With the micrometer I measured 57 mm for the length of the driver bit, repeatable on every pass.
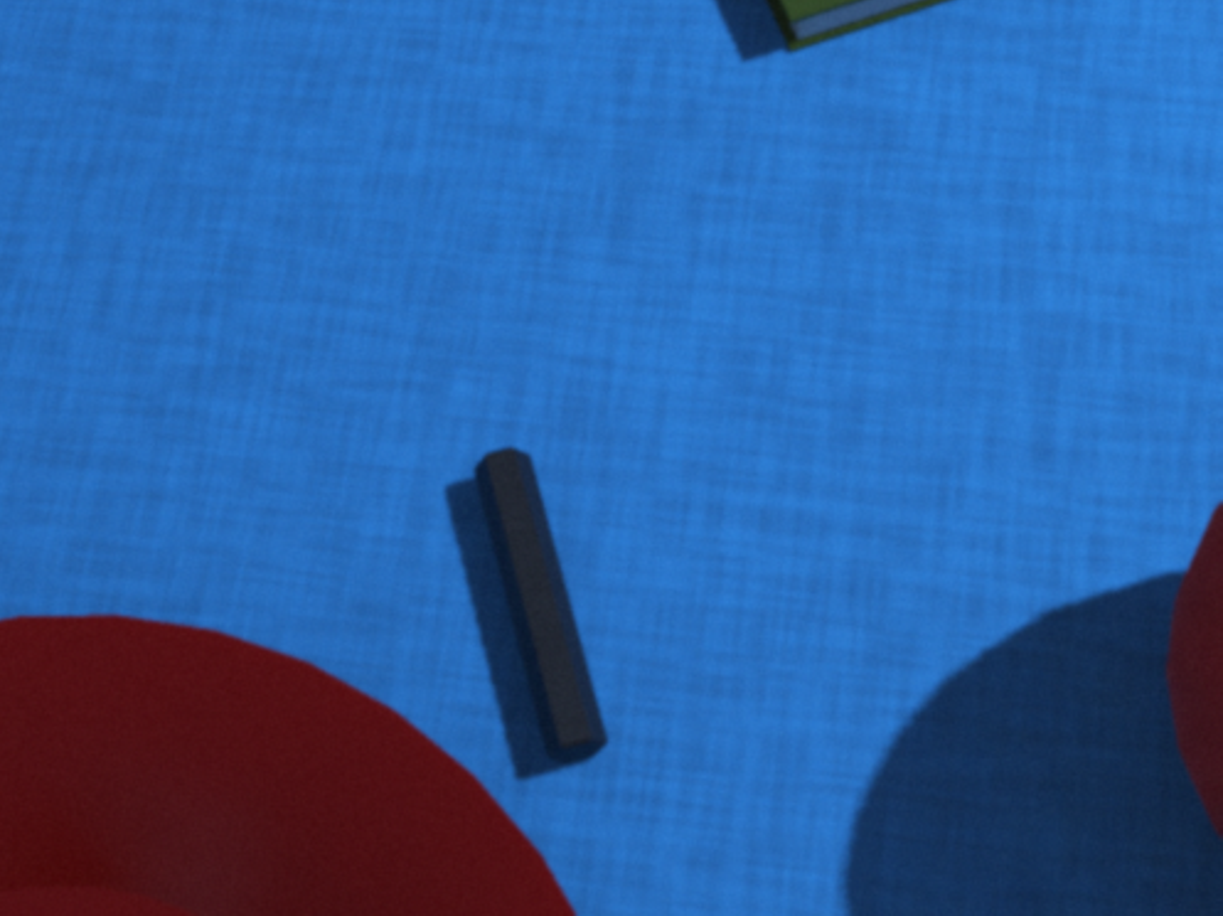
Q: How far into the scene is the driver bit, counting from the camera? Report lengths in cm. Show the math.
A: Real span = 5.7 cm (given)
Endpoints: (499, 449), (580, 759)
Span in the image = √((580 - 499)² + (759 - 449)²) = 320 px
Focal length ≈ 2520 px
Distance from the camera = focal length × real span / span in the image = 2520 × 5.7 / 320 = 44.9 cm
